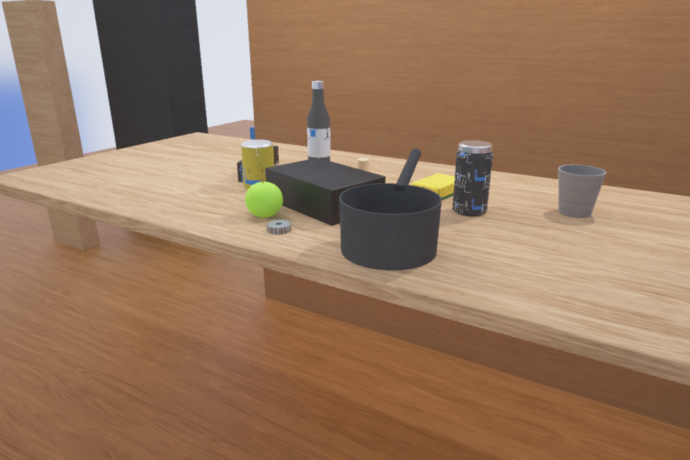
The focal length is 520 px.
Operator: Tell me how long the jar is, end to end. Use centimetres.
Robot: approximately 15 centimeters
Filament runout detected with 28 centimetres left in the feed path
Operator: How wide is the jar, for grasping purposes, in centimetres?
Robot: approximately 6.8 centimeters
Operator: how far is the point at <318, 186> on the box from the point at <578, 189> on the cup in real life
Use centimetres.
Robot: approximately 51.3 centimeters
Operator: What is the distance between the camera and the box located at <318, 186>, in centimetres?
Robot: approximately 100.4 centimeters
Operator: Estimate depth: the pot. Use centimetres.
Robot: approximately 79.2 centimeters
